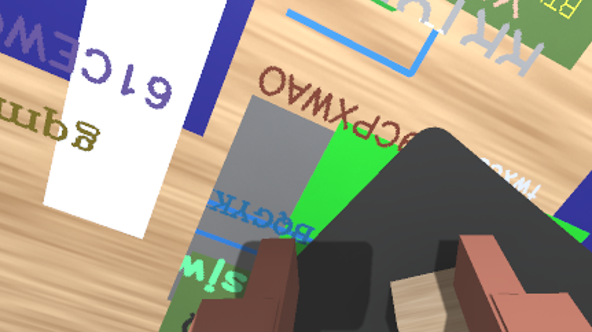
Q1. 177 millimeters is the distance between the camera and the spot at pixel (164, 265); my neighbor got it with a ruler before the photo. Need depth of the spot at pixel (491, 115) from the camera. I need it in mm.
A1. 128 millimeters.

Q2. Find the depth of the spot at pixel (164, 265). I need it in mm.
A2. 177 millimeters.

